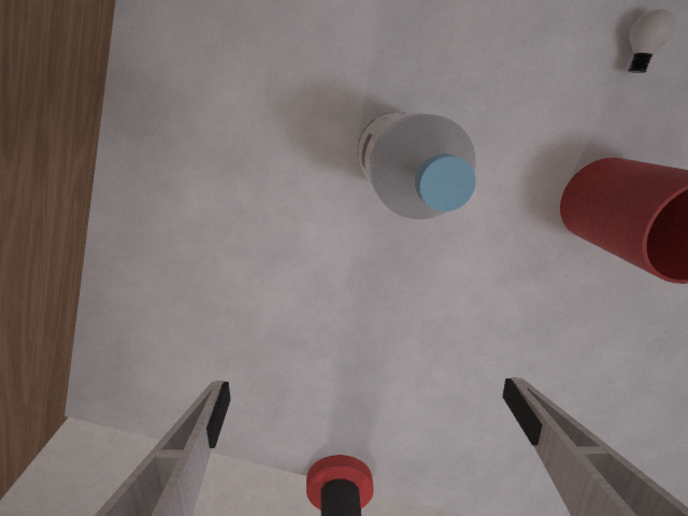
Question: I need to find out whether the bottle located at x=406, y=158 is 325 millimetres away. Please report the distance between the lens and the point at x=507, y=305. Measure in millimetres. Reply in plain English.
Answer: In camera coordinates, the point at x=507, y=305 has a depth of 454 millimetres.

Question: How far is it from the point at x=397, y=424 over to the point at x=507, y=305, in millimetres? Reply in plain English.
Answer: A straight line from the point at x=397, y=424 to the point at x=507, y=305 would be 204 millimetres long.

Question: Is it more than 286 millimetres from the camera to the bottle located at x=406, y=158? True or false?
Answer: false

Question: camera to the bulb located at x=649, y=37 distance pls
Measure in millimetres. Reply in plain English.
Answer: Measured from the camera, the bulb located at x=649, y=37 is 339 millimetres away.

